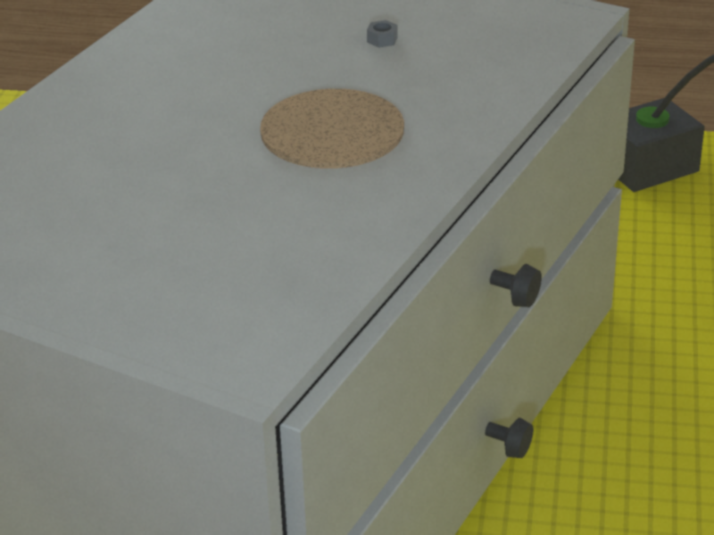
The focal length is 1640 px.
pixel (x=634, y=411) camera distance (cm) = 121.1
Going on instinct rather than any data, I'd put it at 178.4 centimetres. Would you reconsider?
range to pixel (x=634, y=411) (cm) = 121.1
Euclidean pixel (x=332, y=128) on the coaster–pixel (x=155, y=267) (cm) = 17.1
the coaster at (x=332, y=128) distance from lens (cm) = 103.1
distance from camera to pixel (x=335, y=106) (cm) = 105.3
